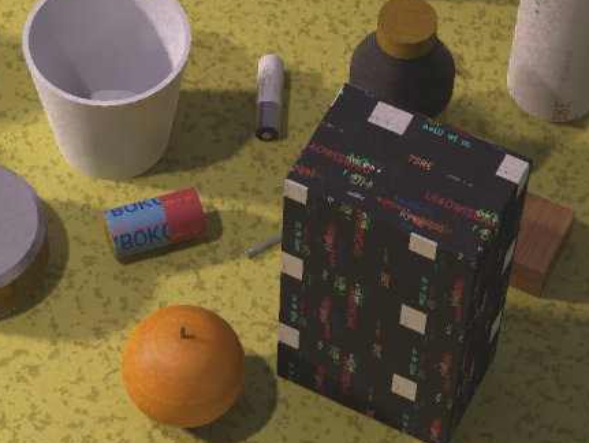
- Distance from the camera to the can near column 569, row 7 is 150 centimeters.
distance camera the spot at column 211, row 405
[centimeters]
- approximately 142.6 centimetres
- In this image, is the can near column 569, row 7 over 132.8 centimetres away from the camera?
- yes
